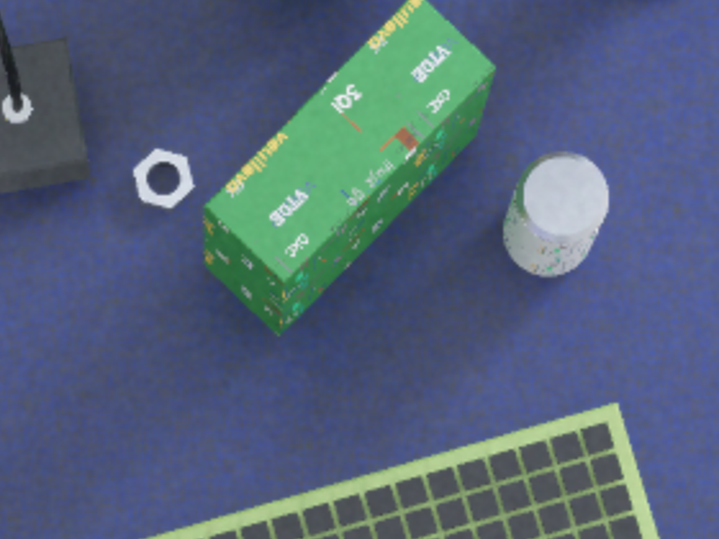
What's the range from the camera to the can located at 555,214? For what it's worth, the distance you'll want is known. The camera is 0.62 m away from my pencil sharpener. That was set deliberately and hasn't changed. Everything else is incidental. 2.9 m
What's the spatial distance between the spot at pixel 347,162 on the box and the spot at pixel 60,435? 0.3 m
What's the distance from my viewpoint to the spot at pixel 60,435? 3.01 m
